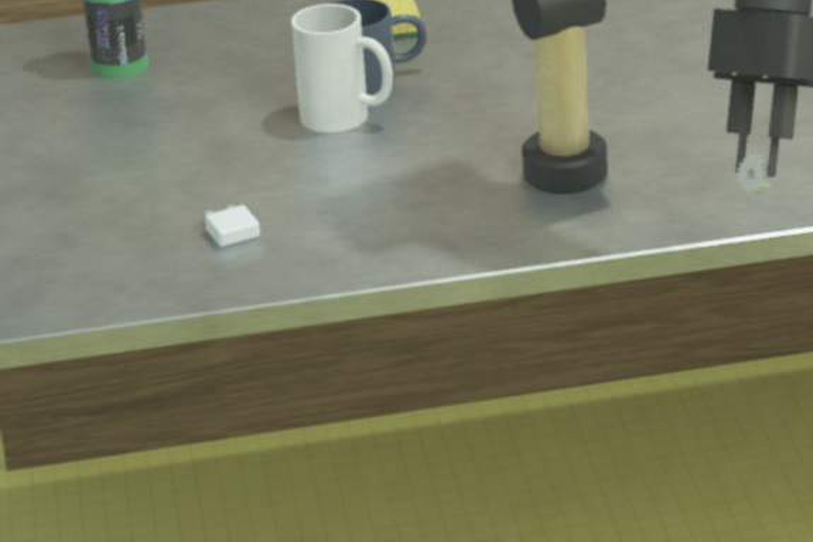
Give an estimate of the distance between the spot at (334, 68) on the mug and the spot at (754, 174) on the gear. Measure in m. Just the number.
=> 0.59
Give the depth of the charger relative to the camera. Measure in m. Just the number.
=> 2.69
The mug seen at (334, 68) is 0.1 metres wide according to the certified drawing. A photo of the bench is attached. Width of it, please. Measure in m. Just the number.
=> 0.1
